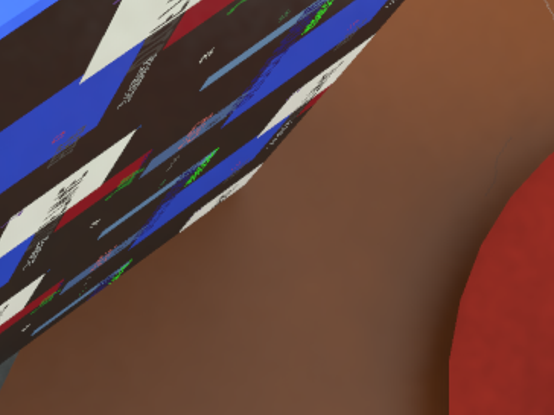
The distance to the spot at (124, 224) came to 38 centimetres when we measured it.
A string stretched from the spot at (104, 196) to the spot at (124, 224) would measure 5.6 centimetres.
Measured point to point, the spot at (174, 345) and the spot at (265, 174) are 5 centimetres apart.
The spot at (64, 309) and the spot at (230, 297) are 4.9 centimetres apart.
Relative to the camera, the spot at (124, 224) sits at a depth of 38 centimetres.
